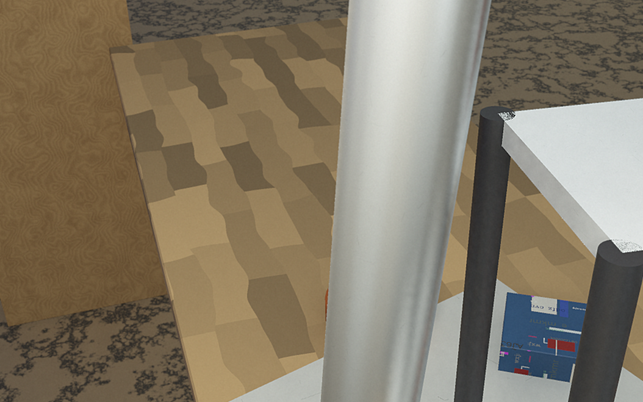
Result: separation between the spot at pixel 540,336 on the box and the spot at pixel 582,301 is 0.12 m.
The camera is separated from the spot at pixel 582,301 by 0.849 m.
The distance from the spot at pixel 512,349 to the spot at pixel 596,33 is 3.079 m.
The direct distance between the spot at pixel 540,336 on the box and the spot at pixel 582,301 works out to 0.12 m.
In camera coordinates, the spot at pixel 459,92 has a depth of 0.272 m.
